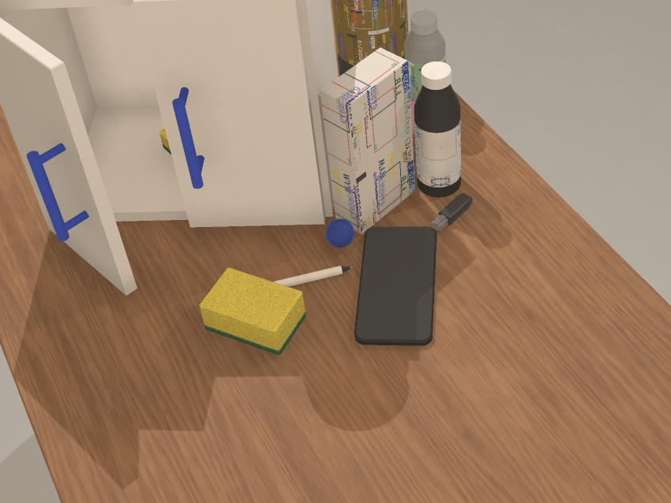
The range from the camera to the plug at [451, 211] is 116 cm.
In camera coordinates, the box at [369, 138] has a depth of 109 cm.
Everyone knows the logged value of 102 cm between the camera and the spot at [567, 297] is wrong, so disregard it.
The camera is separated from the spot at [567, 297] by 108 cm.
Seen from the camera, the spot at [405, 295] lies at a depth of 109 cm.
